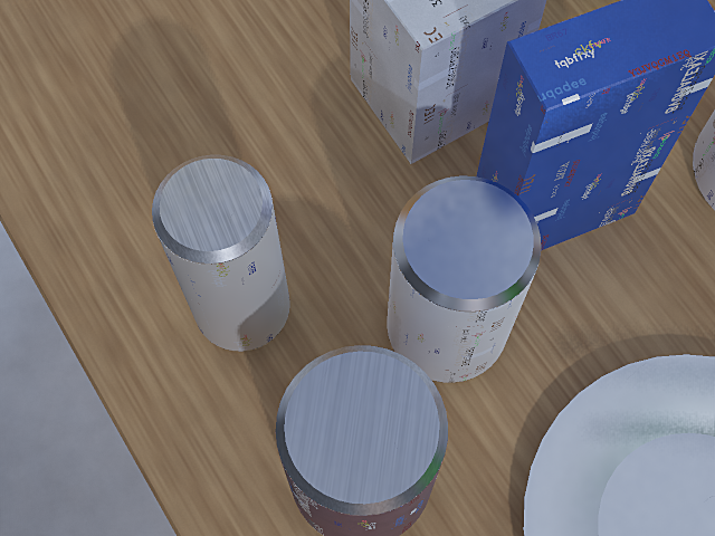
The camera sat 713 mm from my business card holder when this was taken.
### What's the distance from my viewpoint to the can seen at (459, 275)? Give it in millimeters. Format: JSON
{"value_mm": 457}

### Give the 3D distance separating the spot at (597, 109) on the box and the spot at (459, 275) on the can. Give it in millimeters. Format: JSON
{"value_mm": 92}

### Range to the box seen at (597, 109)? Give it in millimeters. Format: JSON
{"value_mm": 448}

